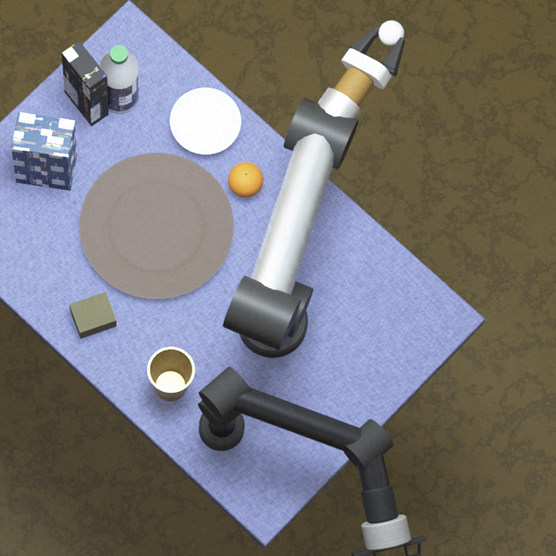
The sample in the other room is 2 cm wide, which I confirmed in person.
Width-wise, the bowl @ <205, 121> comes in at 12 cm.
